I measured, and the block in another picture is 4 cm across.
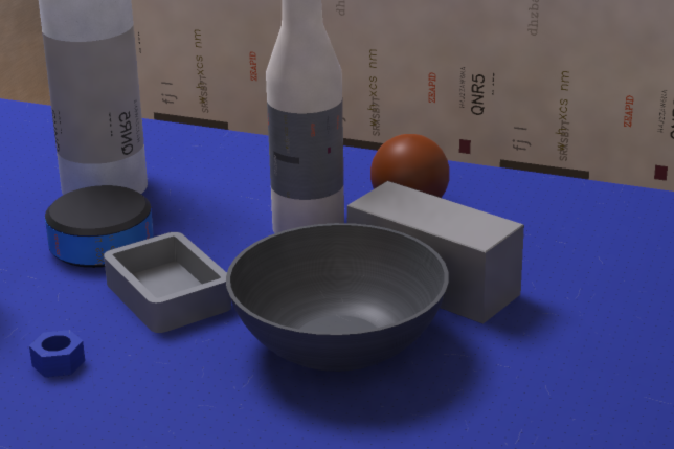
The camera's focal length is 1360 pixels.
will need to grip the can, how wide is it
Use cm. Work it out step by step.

Distance from the camera ≈ 108.1 cm
Endpoints: (47, 232), (151, 219)
Apparent span = √((151 − 47)² + (232 − 219)²) = 105 px
Physical span = distance from the camera × apparent span / focal length = 108.1 × 105 / 1360 = 8.3 cm
